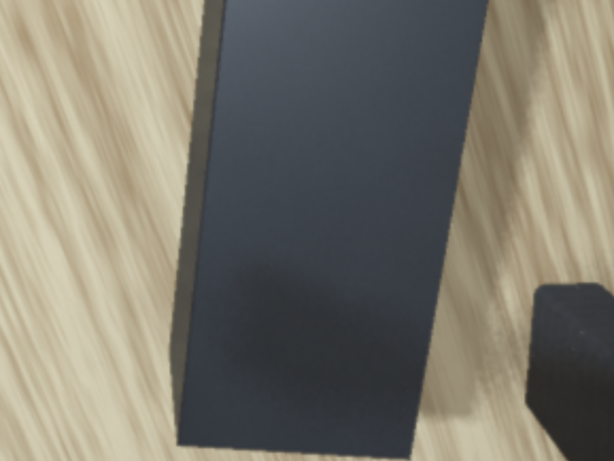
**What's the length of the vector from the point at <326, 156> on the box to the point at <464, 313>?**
4 inches

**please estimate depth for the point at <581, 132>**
12 inches

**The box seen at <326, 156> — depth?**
9 inches

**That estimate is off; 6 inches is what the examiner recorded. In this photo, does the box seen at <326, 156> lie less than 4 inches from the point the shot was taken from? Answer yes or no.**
No

